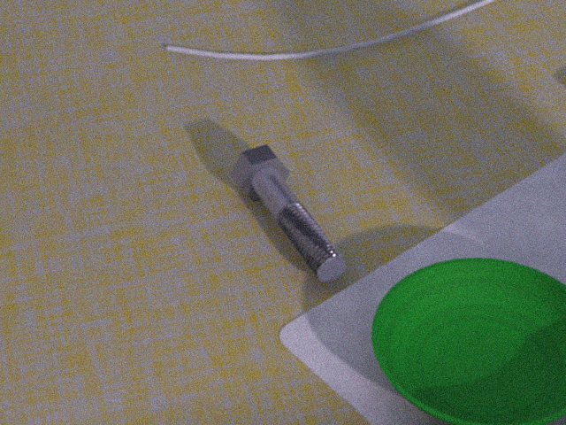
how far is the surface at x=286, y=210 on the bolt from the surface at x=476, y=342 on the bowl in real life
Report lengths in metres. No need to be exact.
0.15 meters
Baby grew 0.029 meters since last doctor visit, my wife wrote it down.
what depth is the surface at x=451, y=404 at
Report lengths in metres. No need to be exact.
0.65 meters
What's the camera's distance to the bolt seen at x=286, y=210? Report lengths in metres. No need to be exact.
0.75 meters
